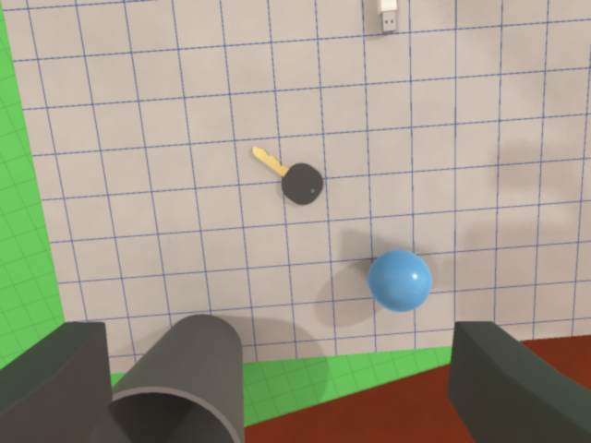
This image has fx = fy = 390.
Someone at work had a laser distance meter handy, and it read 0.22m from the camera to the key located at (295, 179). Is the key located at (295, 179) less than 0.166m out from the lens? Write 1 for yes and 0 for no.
0
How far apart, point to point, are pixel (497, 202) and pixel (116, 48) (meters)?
0.228
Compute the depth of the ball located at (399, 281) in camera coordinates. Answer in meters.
0.201
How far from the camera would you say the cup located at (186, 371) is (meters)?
0.163
